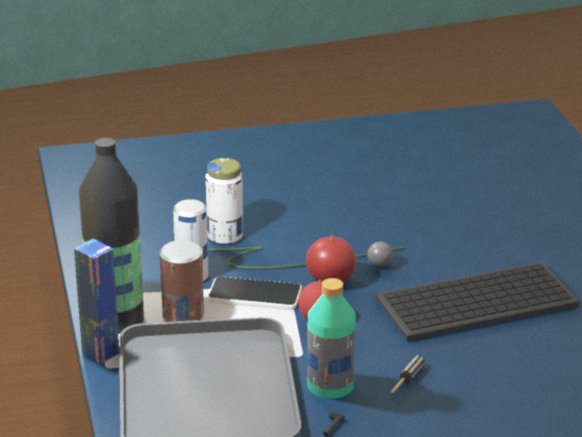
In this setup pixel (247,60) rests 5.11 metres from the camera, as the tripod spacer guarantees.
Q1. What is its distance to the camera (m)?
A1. Using the given value, 5.11 metres.

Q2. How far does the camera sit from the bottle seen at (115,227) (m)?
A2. 2.32 metres.

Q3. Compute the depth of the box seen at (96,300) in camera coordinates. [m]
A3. That's 2.29 metres.

